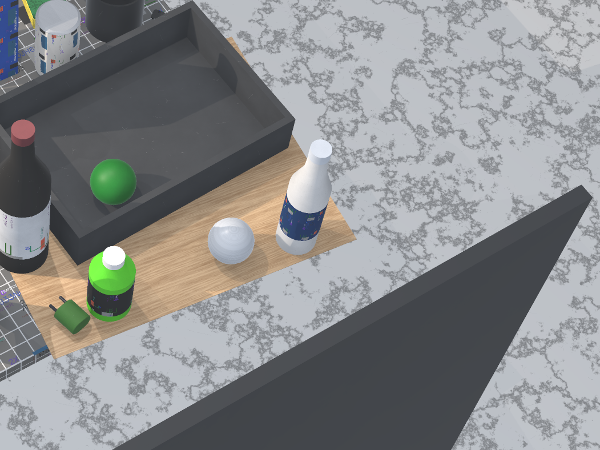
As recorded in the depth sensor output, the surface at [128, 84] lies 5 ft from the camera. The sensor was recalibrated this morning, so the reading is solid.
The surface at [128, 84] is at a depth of 5 ft.
